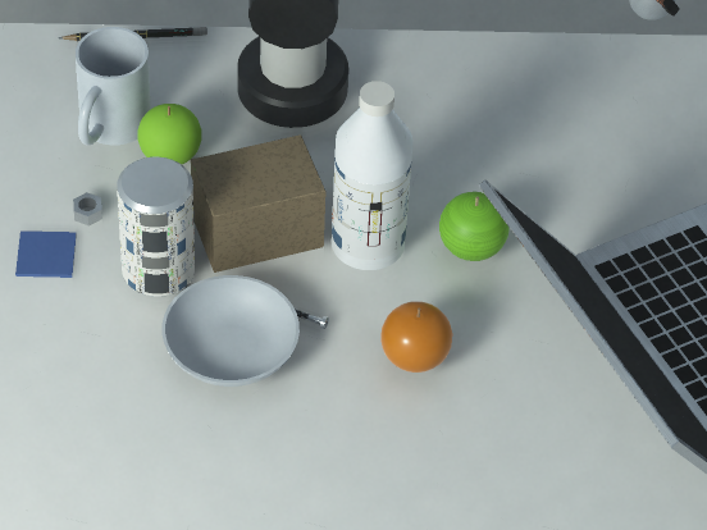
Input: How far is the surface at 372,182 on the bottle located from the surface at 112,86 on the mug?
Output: ~0.28m
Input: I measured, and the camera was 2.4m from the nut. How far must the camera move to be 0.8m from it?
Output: That comes to 1.6m.
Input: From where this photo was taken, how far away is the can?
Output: 2.25m.
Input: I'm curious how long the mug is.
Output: It's 0.11m long.
